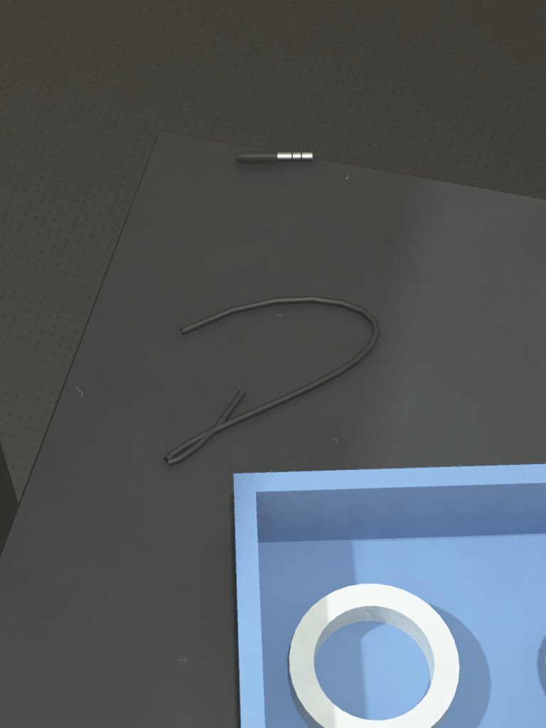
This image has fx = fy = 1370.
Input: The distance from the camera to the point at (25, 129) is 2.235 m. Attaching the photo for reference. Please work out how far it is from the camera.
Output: 2.235 m
